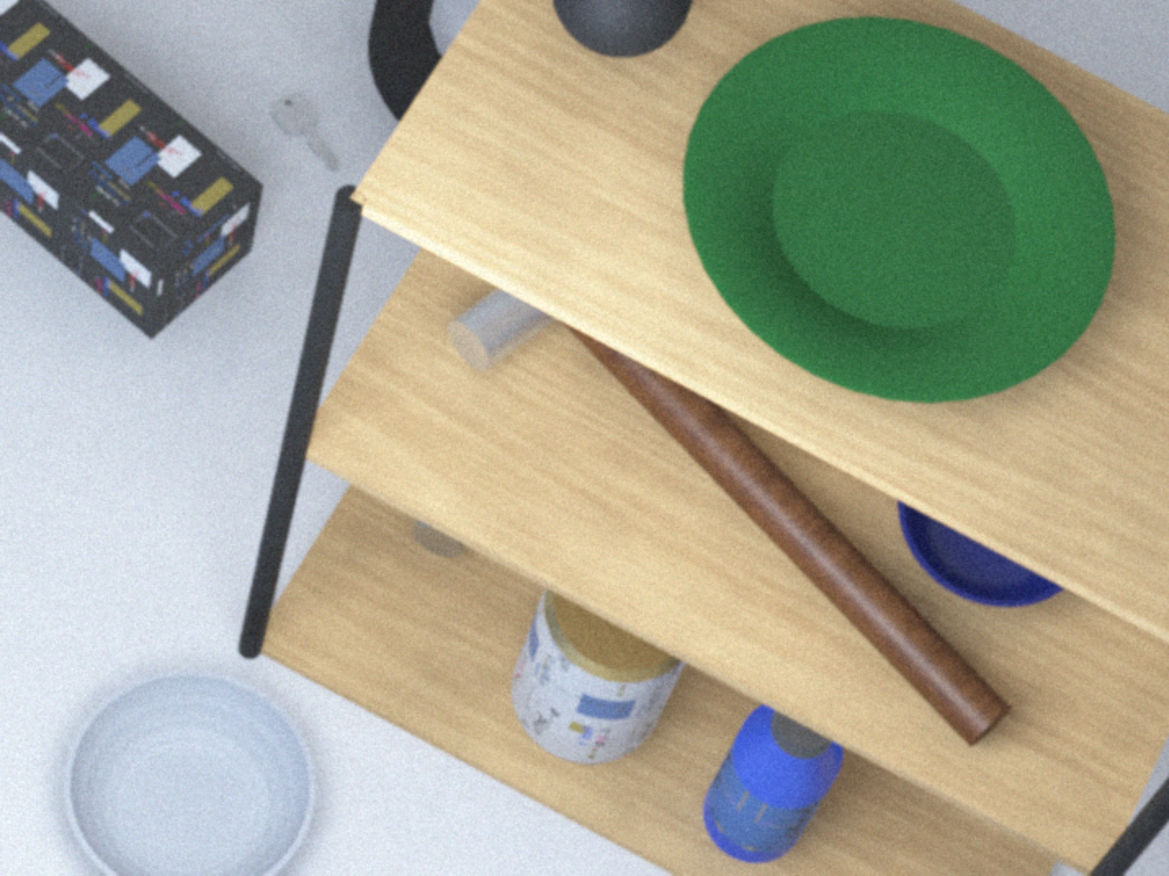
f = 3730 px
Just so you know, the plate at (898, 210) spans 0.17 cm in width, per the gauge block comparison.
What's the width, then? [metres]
It looks closer to 0.17 meters, so I'd double-check that 0.17 cm.
